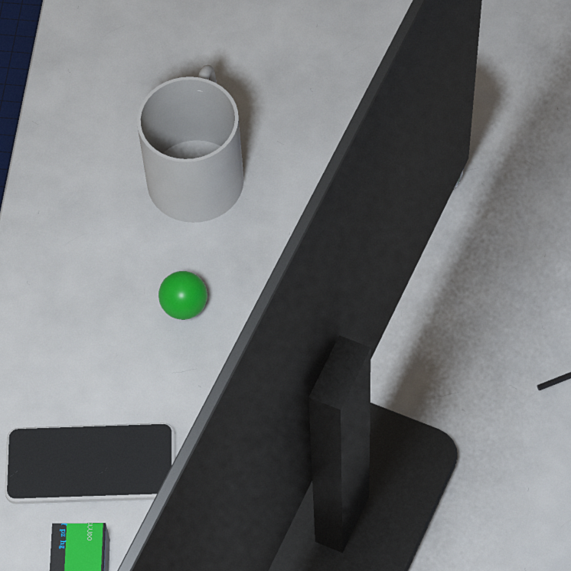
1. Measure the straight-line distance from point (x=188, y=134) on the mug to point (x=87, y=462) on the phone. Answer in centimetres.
33cm
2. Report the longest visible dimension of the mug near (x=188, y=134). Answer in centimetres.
13cm
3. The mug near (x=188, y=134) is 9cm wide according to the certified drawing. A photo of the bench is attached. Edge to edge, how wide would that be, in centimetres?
9cm
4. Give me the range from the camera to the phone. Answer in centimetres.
193cm
